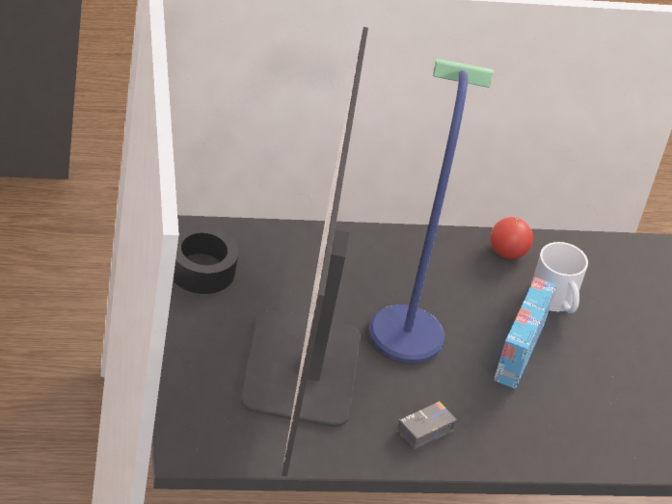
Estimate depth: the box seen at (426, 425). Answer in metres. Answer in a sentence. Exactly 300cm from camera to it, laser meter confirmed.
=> Measured from the camera, the box seen at (426, 425) is 3 m away.
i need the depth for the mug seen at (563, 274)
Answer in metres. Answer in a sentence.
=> Measured from the camera, the mug seen at (563, 274) is 3.2 m away.
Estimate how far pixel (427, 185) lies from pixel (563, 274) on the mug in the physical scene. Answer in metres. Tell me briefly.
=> Straight-line distance, pixel (563, 274) on the mug to pixel (427, 185): 0.62 m.
